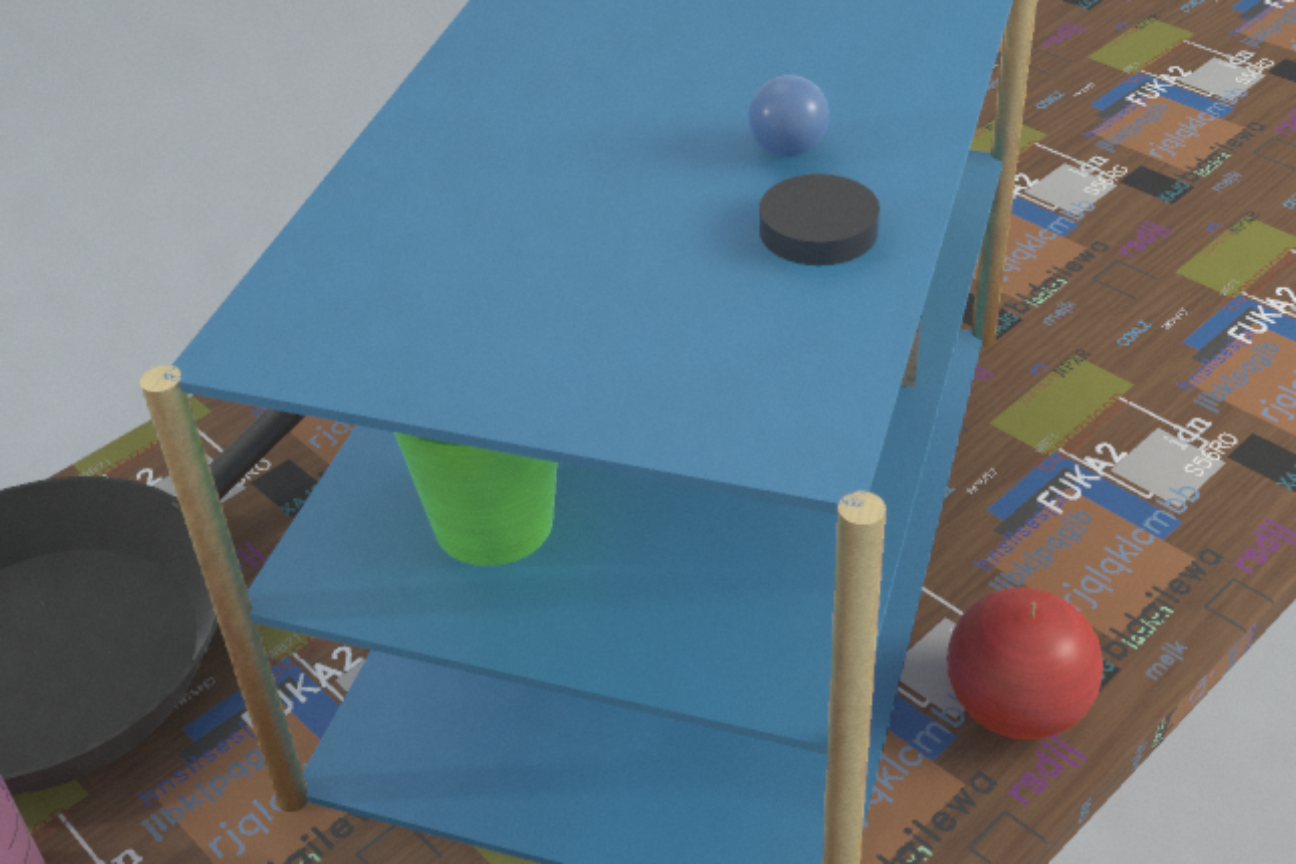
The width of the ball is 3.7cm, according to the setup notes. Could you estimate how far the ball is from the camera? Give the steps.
Physical size = 3.7 cm, as given
Opposite edges: (761, 143), (816, 88)
Apparent size = √((816 - 761)² + (143 - 88)²) = 78 px
Focal length ≈ 1600 px
Distance from the camera = focal length · physical size / apparent size = 1600 · 3.7 / 78 = 75.9 cm
